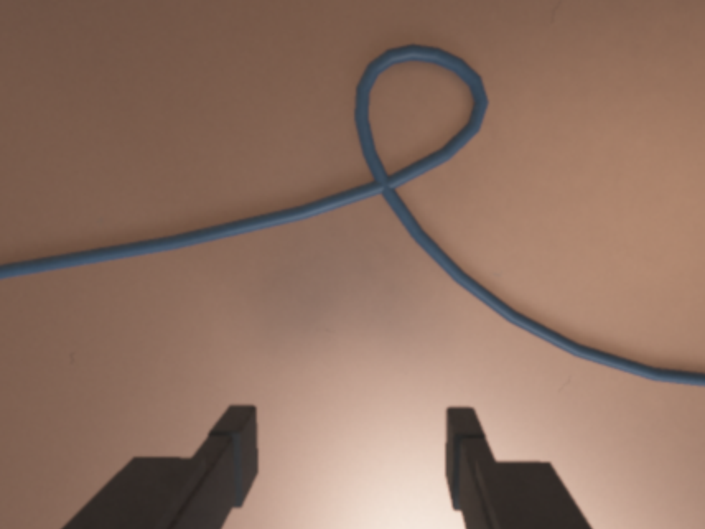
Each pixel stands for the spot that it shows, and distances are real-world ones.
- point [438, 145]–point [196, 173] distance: 99 millimetres
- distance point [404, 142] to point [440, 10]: 52 millimetres
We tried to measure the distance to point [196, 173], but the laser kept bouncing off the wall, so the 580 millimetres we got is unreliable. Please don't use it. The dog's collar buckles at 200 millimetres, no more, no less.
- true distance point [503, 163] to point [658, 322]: 98 millimetres
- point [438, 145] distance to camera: 215 millimetres
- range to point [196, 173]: 218 millimetres
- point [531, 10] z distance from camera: 207 millimetres
